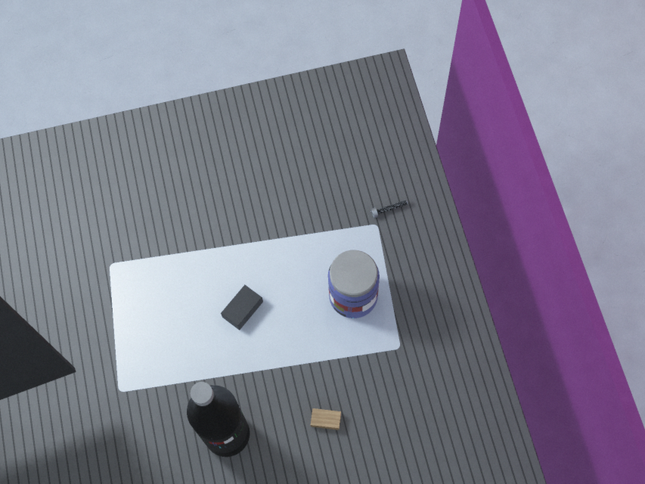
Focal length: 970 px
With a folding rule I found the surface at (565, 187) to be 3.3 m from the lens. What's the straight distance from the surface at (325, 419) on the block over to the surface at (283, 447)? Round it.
approximately 0.1 m
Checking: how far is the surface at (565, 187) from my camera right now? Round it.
3.3 m
